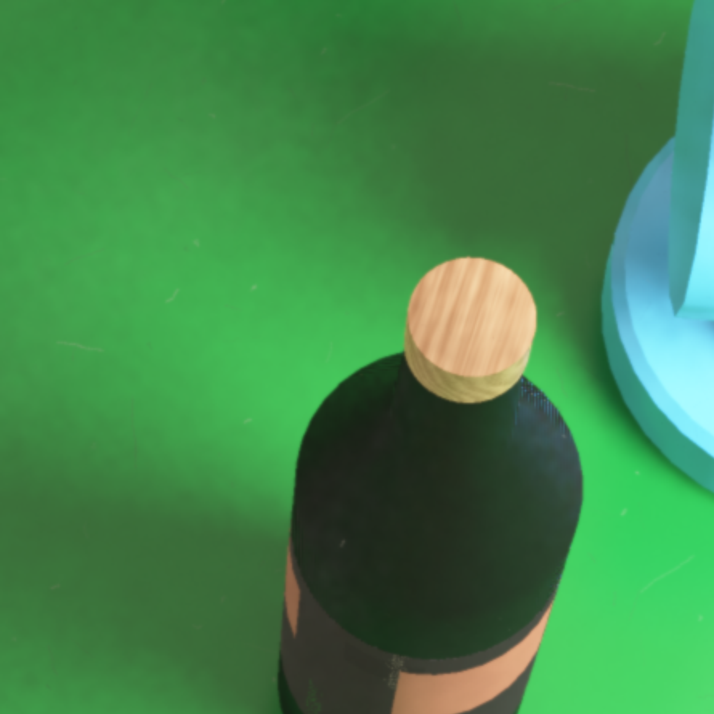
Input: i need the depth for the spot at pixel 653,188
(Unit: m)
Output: ~1.151 meters.
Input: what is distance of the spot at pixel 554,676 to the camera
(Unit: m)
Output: ~1.127 meters.
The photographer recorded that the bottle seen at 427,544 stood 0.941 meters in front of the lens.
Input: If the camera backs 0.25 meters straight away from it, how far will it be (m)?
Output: 1.191 meters.
